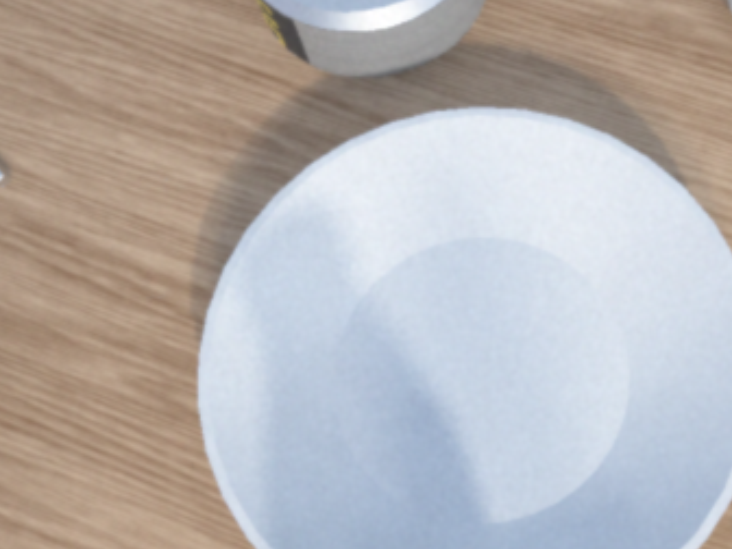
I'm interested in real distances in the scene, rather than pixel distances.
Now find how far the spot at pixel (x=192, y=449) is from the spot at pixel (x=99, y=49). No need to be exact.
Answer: ~16 cm
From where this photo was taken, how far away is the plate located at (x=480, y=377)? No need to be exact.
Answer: ~29 cm
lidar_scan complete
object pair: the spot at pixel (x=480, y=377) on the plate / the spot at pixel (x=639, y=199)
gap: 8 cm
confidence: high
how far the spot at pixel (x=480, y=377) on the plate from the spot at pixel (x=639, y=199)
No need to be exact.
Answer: 8 cm
